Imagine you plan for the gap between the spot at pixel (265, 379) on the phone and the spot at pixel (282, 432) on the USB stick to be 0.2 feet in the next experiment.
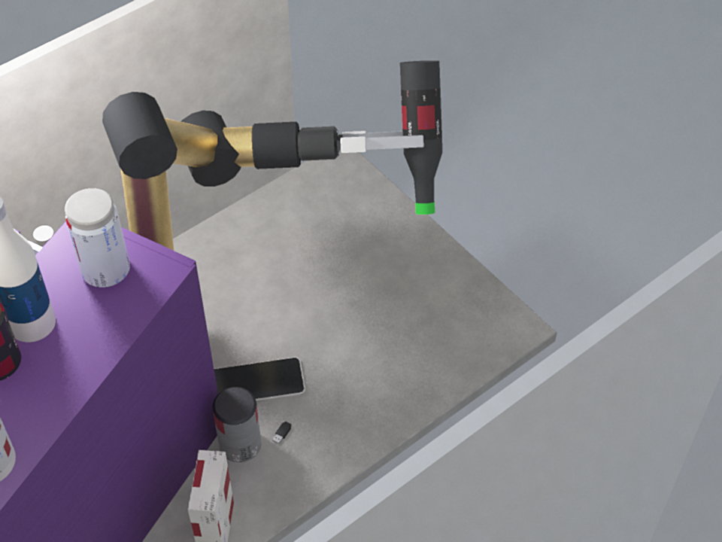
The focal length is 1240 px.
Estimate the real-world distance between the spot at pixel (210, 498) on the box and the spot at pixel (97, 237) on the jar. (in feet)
1.4

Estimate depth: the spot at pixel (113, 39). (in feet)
6.8

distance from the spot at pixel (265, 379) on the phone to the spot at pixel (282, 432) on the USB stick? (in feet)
0.3

